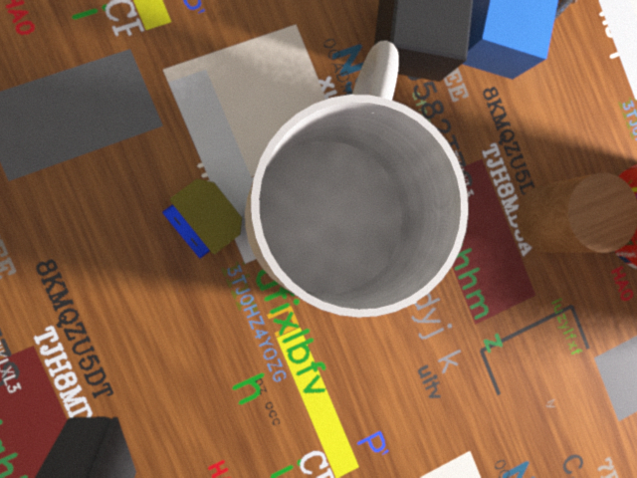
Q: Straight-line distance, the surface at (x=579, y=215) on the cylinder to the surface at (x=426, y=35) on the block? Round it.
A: Roughly 12 centimeters.
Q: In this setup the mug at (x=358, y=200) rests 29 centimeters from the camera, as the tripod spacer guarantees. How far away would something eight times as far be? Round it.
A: It works out to 232 centimeters.
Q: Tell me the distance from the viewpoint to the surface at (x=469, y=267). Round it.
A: It's 30 centimeters away.
